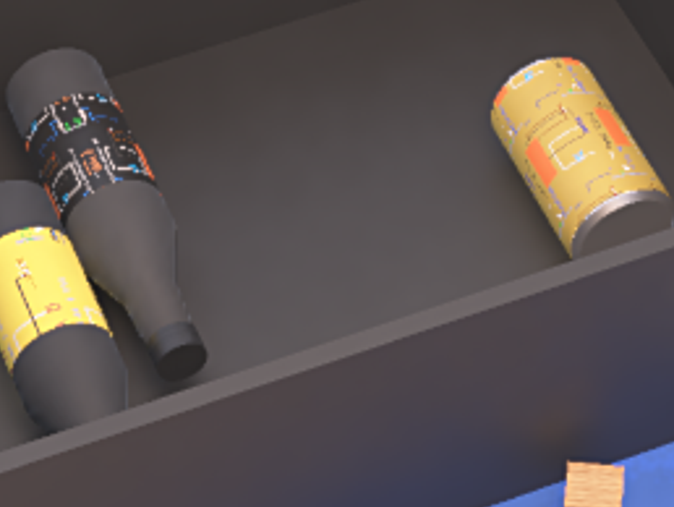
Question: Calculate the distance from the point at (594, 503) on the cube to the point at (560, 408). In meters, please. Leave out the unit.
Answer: 0.05

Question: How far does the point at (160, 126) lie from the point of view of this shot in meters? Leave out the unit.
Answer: 1.8

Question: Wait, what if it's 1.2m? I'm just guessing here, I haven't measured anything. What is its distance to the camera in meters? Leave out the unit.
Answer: 1.8

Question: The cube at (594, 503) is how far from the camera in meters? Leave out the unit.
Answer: 1.58

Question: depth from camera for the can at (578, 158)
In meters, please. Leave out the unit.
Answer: 1.69

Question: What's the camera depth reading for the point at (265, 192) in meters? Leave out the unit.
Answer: 1.76

